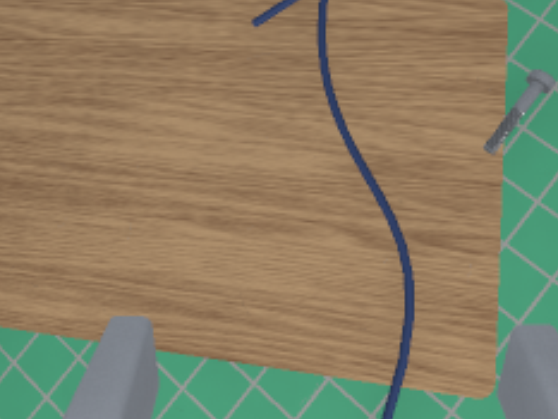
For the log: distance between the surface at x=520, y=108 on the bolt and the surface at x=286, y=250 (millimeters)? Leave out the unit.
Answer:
161
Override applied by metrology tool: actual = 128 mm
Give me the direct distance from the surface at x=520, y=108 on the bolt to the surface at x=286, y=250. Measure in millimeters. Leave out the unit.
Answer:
128
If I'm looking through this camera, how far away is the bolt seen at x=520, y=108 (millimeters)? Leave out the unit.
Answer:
266
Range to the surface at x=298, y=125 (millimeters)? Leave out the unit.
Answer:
290
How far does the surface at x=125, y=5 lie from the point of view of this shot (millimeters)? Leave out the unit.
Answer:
308
